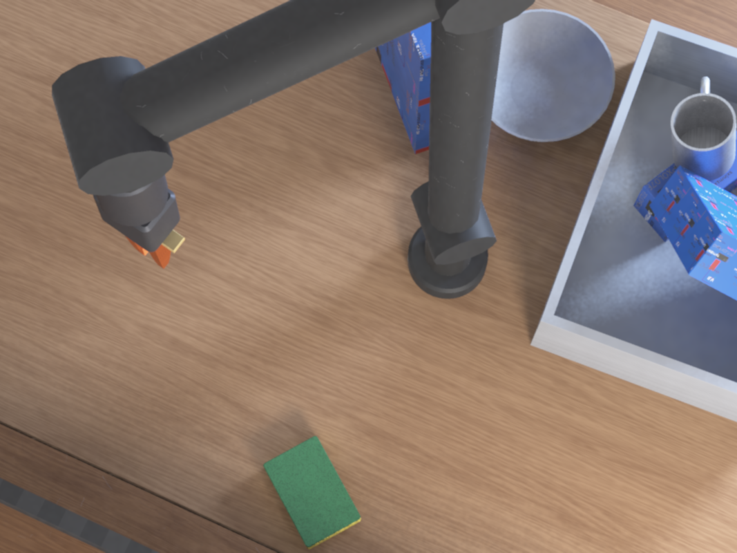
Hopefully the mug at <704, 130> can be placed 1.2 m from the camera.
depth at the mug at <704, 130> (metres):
1.7
